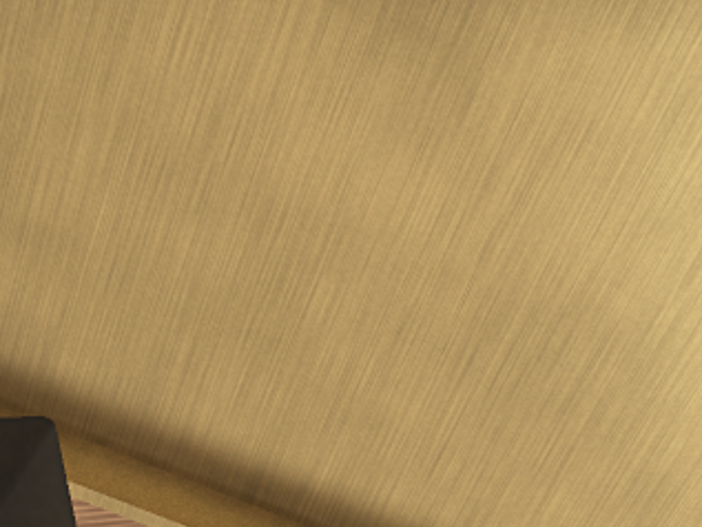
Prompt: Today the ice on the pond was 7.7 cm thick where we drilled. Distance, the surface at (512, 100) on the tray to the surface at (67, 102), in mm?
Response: 87 millimeters

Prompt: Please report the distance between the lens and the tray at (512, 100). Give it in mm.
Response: 220 millimeters

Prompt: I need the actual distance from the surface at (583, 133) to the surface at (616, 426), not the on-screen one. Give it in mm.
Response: 68 millimeters

